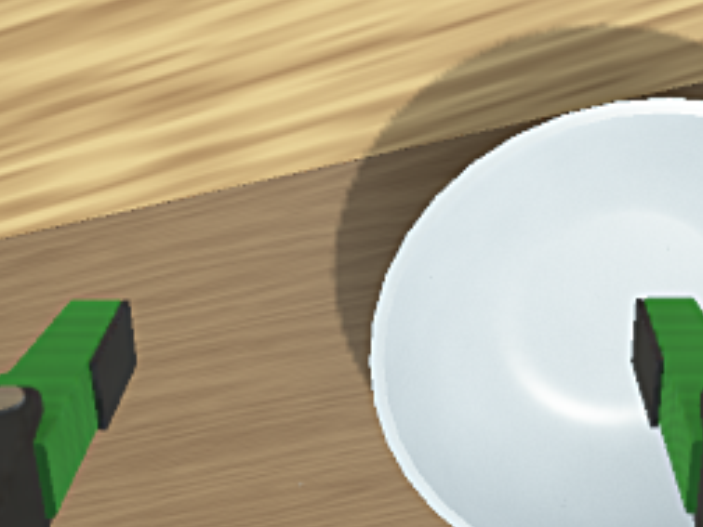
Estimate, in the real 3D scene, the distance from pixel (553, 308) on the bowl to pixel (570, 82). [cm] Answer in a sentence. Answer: My estimate is 5.6 cm.
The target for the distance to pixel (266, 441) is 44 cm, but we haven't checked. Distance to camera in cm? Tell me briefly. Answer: About 30.3 cm from the camera.
